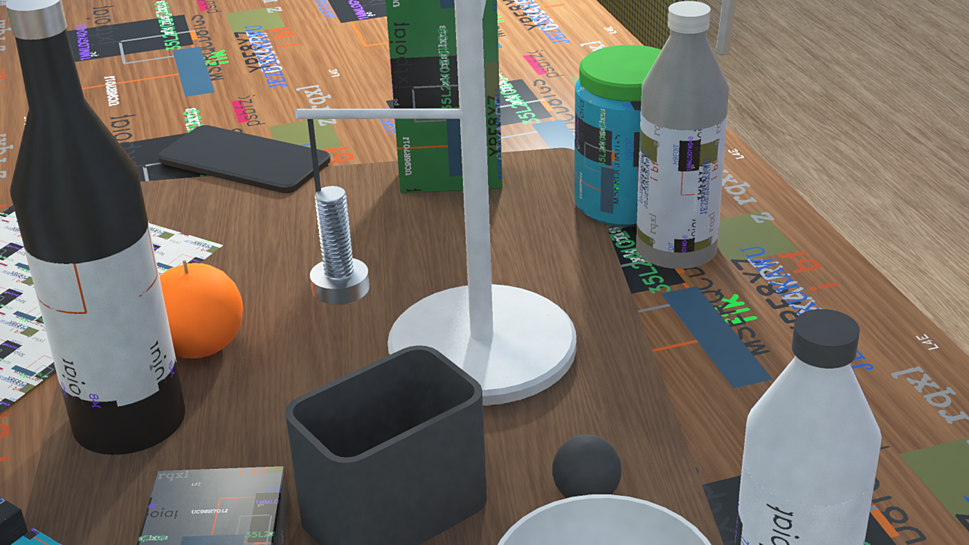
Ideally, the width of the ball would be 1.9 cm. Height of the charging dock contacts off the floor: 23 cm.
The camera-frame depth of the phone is 120.4 cm.
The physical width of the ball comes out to 4.1 cm.
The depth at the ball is 79.6 cm.
